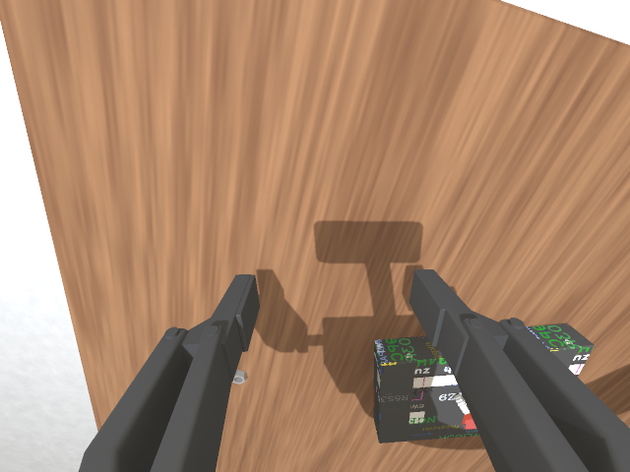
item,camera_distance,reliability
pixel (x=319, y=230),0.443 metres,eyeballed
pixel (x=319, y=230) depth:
0.15 metres
